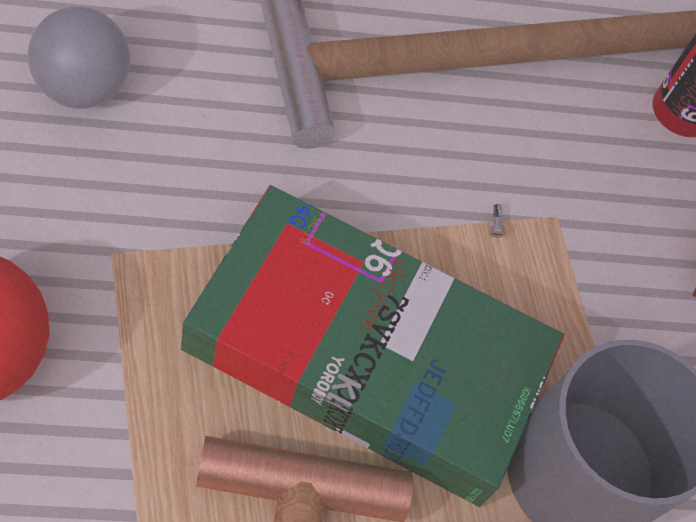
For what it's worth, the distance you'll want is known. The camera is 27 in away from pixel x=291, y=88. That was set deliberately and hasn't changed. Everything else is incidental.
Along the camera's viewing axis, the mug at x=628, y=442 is 25 in out.
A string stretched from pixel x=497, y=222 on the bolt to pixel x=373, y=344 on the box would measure 5 in.
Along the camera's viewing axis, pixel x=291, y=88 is 27 in out.
